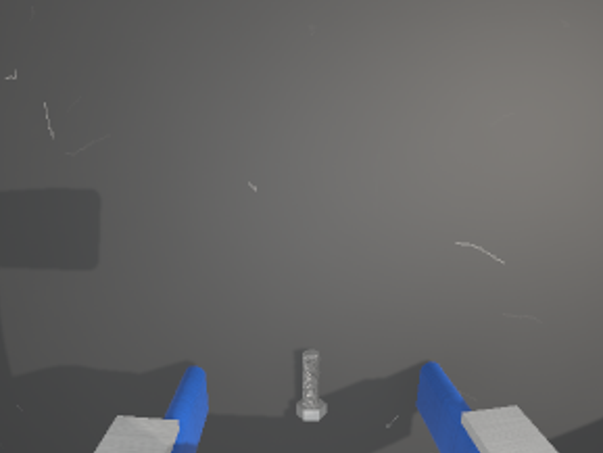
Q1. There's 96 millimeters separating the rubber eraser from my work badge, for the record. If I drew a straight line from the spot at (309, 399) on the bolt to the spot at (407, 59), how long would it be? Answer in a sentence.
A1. I'd say 119 millimeters.

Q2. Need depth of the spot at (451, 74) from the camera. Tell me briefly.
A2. 137 millimeters or so.

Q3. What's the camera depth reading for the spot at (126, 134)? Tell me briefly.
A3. Somewhere near 142 millimeters.

